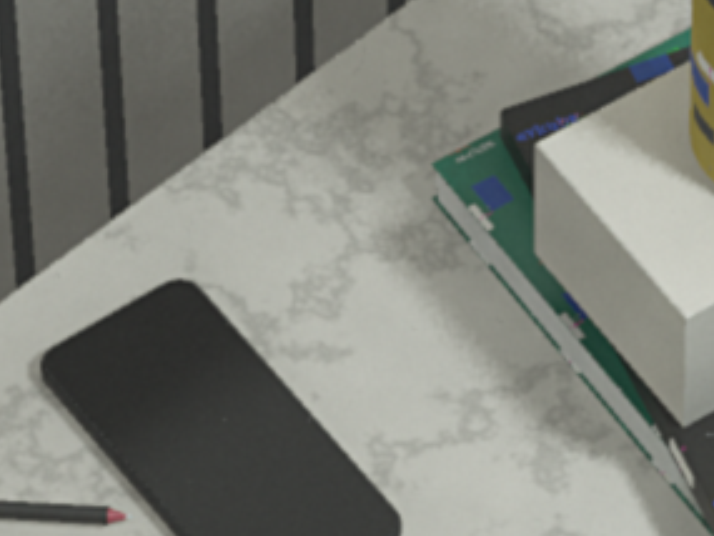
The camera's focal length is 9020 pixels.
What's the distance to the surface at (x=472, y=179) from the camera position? 3.35m.
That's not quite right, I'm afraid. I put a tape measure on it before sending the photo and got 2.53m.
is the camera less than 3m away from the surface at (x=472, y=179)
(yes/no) Yes.
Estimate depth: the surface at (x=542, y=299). 2.51m.
